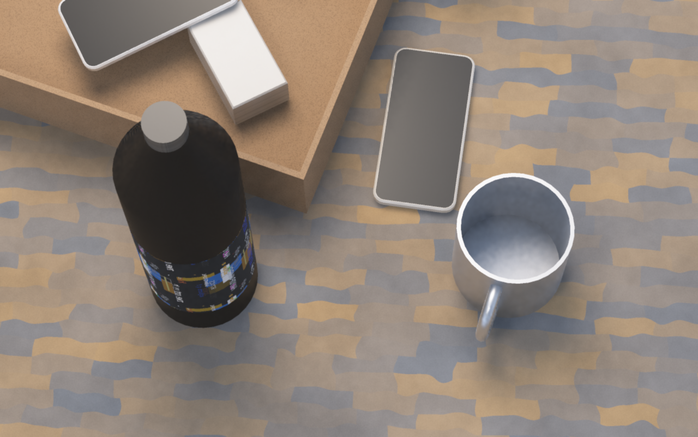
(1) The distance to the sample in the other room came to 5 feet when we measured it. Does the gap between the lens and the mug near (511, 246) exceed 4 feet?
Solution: Yes.
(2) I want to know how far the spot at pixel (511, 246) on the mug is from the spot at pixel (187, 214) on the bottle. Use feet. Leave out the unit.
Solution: 1
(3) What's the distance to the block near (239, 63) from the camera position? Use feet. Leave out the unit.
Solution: 5
